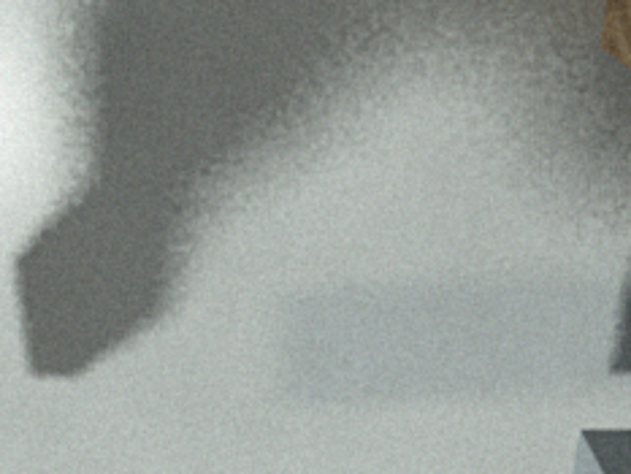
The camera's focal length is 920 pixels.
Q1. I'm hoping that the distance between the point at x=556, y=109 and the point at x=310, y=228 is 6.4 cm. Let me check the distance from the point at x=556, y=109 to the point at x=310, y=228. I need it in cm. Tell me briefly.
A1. Roughly 2.9 cm.

